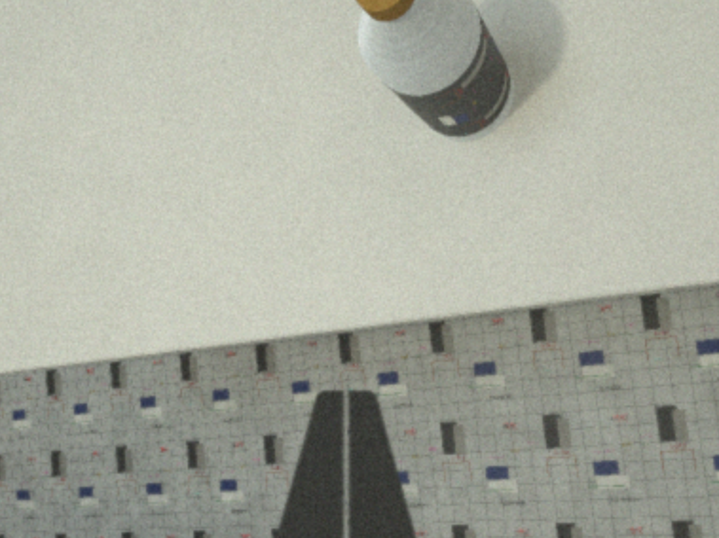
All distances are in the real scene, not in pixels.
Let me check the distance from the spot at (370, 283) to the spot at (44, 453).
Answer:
133.4 cm.
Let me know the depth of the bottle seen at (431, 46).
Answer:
39.8 cm.
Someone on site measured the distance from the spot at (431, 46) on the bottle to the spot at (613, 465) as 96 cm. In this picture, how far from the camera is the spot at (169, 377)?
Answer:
149.9 cm.
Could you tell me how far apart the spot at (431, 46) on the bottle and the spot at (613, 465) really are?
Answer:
96 cm.
